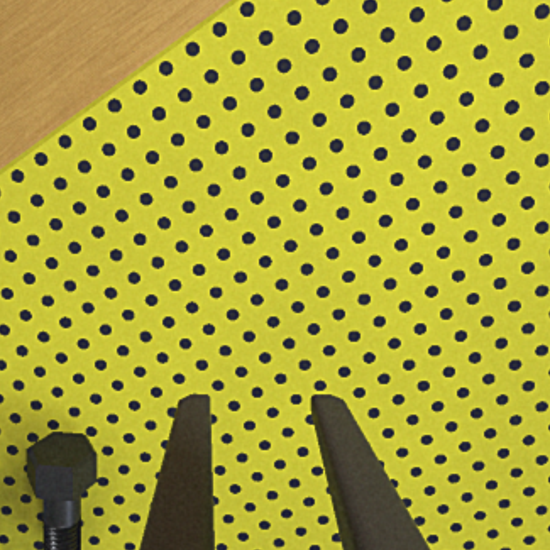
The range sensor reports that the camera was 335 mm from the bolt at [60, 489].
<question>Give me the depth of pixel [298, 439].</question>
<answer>367 mm</answer>
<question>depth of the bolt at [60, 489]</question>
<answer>335 mm</answer>
